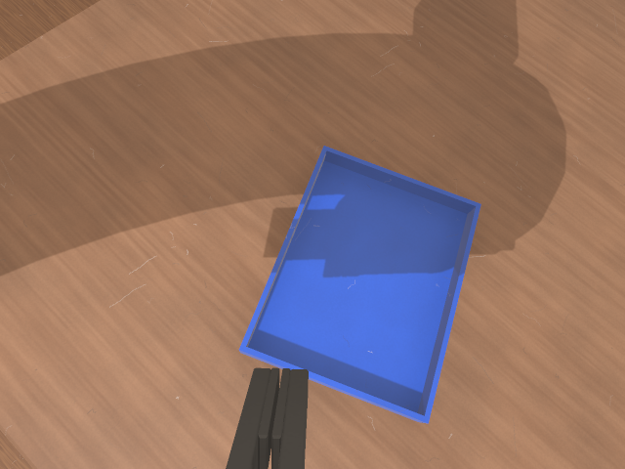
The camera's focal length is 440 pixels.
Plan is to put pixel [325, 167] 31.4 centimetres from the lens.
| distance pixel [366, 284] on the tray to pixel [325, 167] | 6.6 centimetres. |
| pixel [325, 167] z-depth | 23.3 centimetres. |
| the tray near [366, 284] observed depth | 21.3 centimetres. |
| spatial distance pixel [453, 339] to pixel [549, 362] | 4.8 centimetres. |
